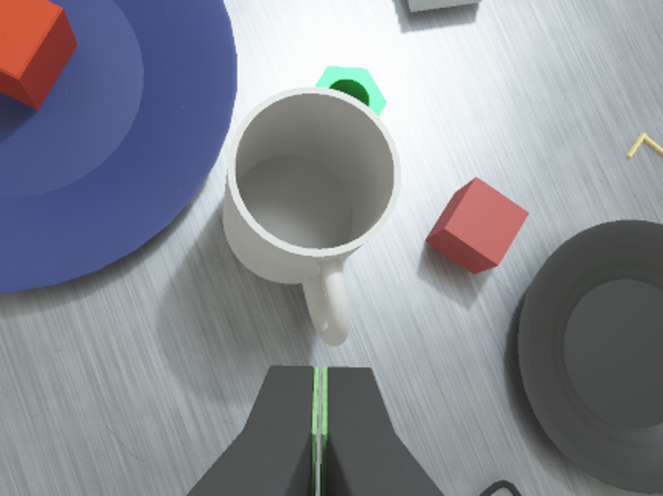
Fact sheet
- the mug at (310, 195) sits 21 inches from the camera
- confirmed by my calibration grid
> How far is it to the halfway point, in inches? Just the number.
10.5
